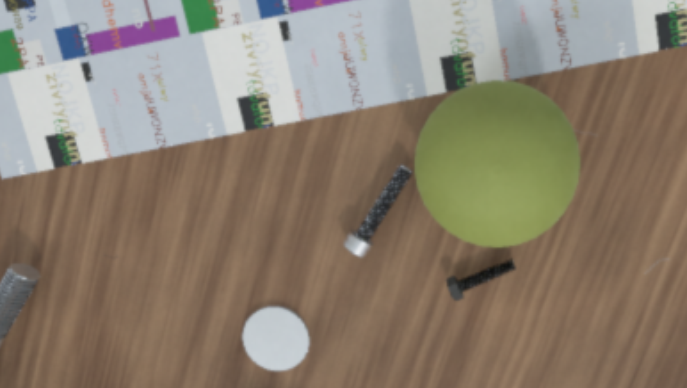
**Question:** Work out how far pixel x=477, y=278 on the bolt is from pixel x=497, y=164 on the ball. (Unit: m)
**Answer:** 0.061

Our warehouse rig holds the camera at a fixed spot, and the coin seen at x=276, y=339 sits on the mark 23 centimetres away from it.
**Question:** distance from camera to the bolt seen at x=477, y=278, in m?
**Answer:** 0.206

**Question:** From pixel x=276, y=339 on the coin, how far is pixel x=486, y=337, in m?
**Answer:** 0.078

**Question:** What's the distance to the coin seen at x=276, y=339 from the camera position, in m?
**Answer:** 0.23

